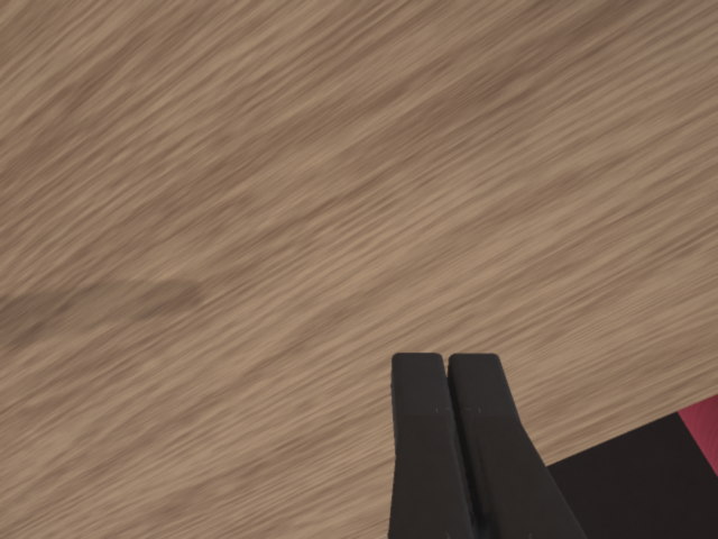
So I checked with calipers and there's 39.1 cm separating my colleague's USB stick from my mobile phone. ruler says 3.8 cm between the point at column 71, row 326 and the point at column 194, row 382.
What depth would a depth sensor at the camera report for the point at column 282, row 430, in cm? 18.9 cm
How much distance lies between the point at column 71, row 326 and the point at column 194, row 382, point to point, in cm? 3.8 cm
